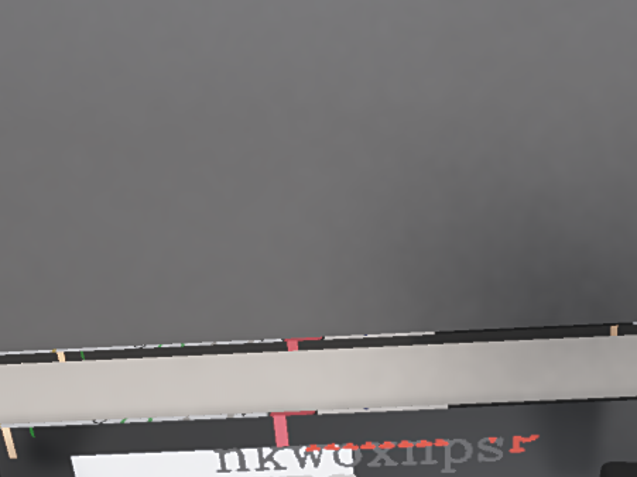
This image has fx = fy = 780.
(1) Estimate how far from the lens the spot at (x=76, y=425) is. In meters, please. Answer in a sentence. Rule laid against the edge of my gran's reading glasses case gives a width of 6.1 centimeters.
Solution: The camera depth at the spot at (x=76, y=425) is 0.118 meters.
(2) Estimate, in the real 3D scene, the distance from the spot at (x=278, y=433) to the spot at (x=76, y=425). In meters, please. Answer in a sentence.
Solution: The Euclidean distance from the spot at (x=278, y=433) to the spot at (x=76, y=425) measures 0.03 meters.
